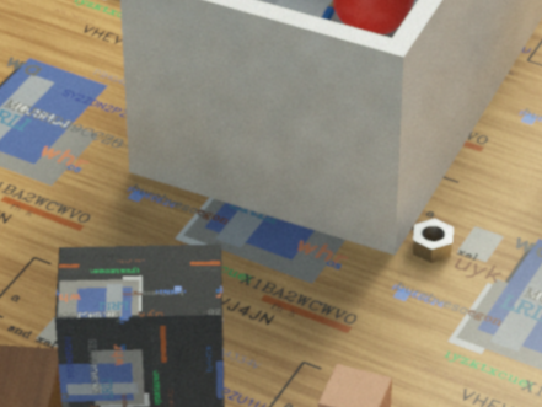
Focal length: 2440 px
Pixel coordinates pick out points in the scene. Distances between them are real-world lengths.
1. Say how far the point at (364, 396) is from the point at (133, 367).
0.17 m
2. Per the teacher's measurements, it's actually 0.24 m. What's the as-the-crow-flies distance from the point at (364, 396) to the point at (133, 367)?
0.24 m
